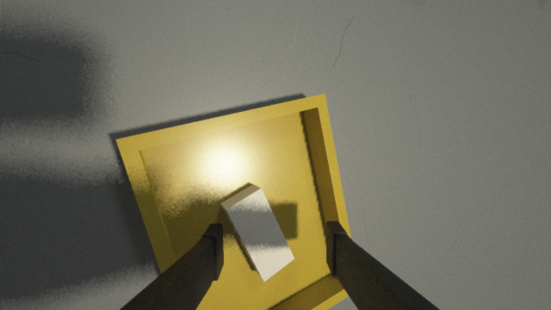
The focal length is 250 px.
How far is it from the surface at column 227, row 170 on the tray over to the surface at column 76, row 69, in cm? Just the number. 9.2
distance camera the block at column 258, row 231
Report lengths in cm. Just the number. 15.5
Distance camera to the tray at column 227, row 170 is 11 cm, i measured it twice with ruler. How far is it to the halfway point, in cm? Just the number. 5.5
